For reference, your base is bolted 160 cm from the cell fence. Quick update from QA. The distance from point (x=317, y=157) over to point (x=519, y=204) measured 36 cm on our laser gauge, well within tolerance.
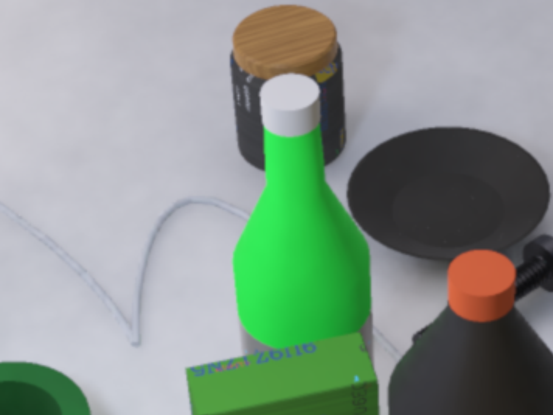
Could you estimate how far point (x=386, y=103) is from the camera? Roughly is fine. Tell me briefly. Along the camera's viewing axis, point (x=386, y=103) is 140 cm out.
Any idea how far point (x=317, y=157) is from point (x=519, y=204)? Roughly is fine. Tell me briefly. Point (x=317, y=157) and point (x=519, y=204) are 36 cm apart.
